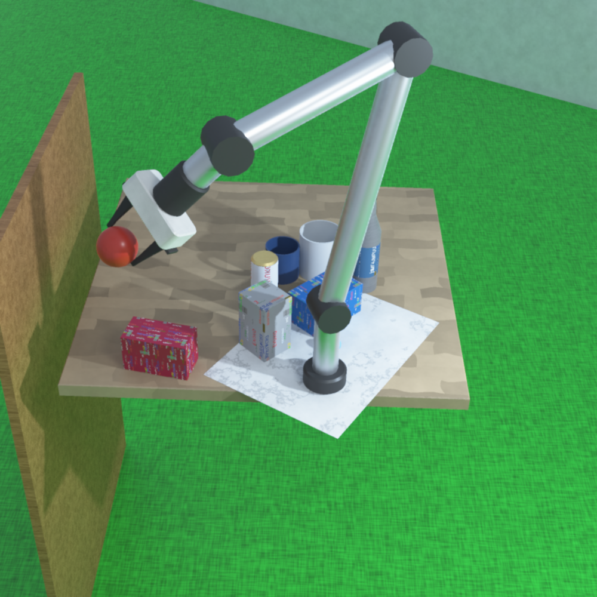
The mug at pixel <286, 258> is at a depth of 6.5 ft.
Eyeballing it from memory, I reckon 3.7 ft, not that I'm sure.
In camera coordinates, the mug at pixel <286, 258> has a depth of 6.5 ft.
